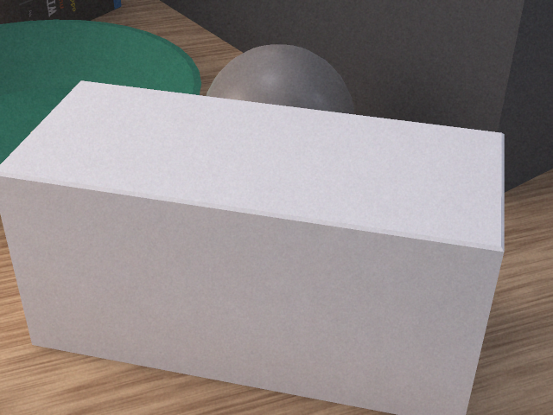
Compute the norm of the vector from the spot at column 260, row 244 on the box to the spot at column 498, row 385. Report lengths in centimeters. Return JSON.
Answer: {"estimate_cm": 8.7}
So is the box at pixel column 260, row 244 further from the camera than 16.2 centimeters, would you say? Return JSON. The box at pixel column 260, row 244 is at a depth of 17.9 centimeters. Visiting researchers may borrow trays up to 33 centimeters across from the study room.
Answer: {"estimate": true}
